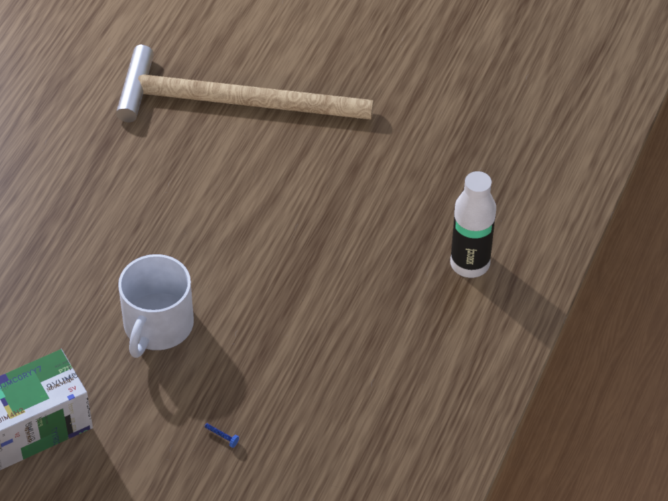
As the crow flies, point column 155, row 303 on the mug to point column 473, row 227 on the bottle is 38 cm.
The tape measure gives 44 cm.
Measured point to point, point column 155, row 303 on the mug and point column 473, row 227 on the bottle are 44 cm apart.
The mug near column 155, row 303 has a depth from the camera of 272 cm.
